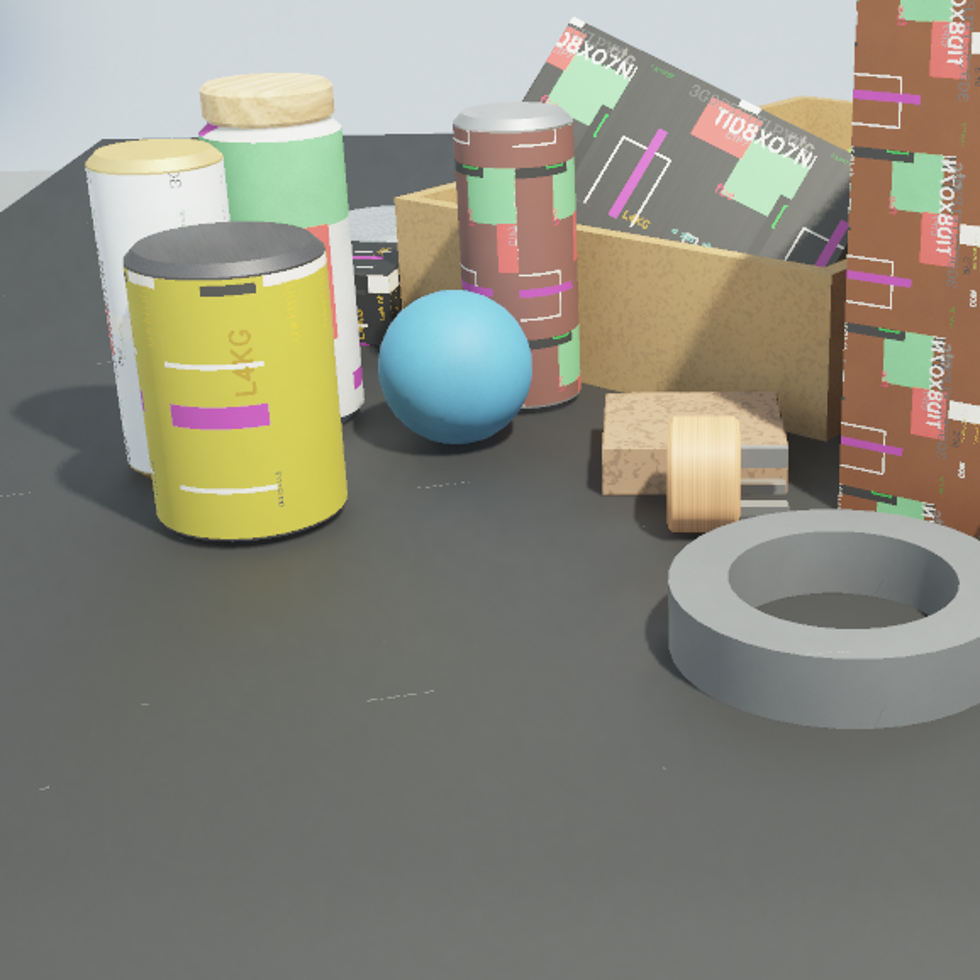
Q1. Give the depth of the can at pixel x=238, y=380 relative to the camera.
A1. 62 centimetres

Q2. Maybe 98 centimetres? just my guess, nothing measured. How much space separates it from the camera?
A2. 62 centimetres

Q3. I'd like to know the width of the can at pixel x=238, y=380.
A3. 7 centimetres

